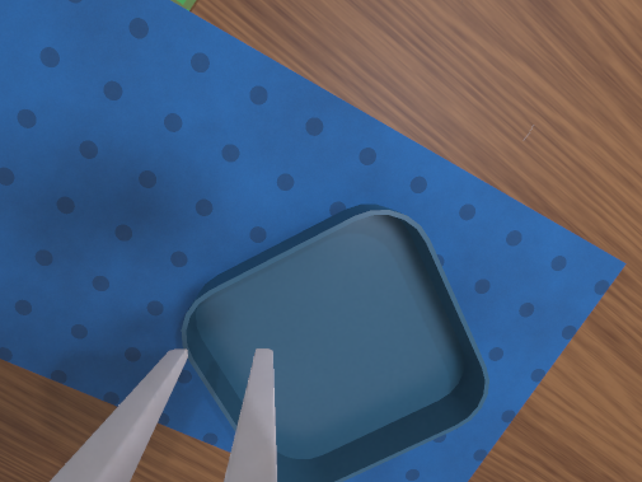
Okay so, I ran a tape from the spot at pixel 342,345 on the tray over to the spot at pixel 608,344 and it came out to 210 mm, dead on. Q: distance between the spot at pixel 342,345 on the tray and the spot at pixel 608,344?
210 mm
